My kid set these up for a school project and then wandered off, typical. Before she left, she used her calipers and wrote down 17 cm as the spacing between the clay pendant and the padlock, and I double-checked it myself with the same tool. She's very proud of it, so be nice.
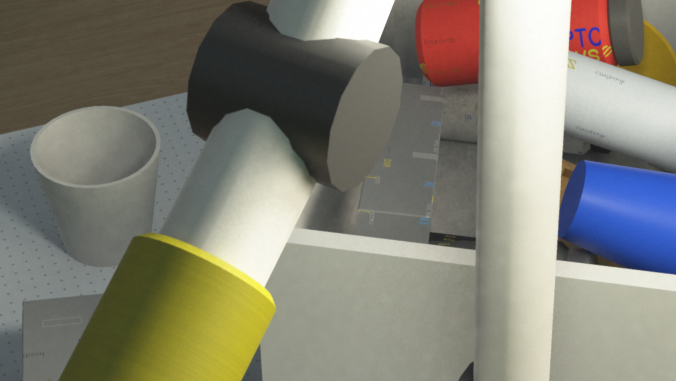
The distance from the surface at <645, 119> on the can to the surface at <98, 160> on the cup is 39.2 cm.
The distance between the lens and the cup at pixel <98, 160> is 133 cm.
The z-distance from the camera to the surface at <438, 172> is 137.6 cm.
